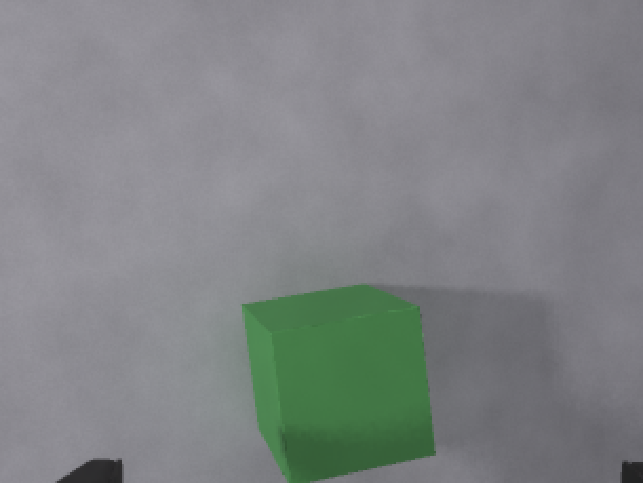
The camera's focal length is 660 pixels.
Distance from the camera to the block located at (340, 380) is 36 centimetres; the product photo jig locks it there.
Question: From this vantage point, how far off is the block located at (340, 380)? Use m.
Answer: 0.36

